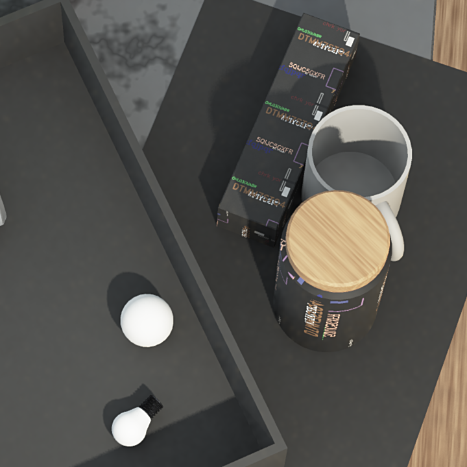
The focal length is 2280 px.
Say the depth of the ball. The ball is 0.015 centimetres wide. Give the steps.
0.015 centimetres can't be right, so I'll go by the picture.
True size ≈ 3.9 cm
Edges: (128, 302), (165, 338)
Size in the image = √((165 - 128)² + (338 - 302)²) = 52 px
Depth = focal length · true size / size in the image = 2280 · 3.9 / 52 = 171.0 cm
